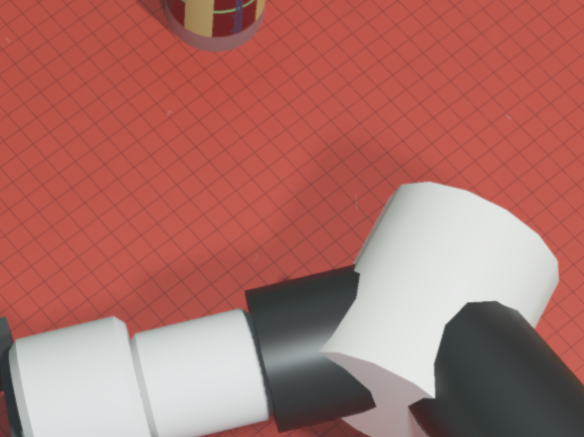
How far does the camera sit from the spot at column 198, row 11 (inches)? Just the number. 46.2
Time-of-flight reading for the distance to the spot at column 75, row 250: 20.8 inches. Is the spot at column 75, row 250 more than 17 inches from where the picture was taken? Yes.
